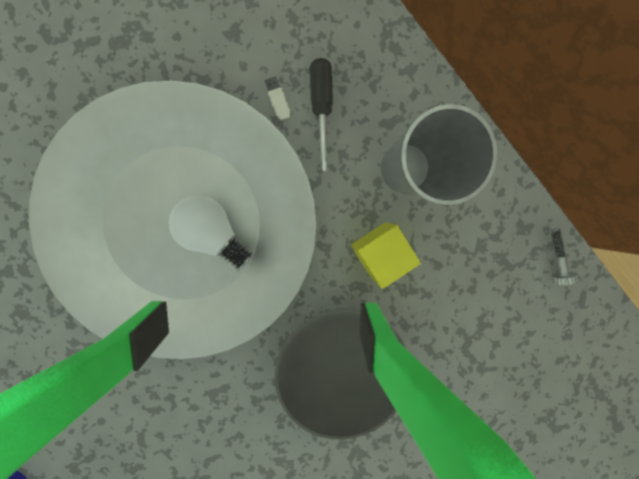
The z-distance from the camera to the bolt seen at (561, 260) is 0.386m.
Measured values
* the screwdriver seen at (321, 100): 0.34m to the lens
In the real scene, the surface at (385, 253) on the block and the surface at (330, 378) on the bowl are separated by 0.155m, point to point.
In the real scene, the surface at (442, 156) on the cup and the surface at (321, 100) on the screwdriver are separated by 0.127m, point to point.
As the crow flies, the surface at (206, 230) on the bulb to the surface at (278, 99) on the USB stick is 0.146m.
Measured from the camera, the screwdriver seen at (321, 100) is 0.34m away.
